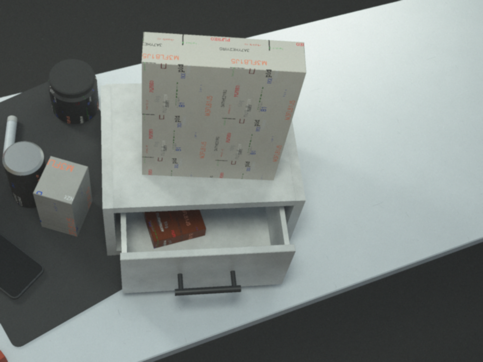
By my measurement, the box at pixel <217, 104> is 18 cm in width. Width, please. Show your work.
Actual span = 18.0 cm (your figure)
There's nothing to calculate: the width is 18.0 cm.
